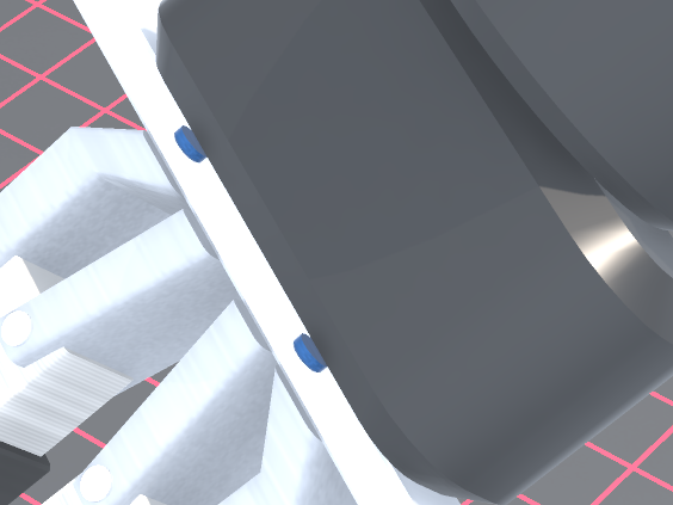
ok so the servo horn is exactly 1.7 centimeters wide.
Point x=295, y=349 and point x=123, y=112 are 26.8 centimeters apart.
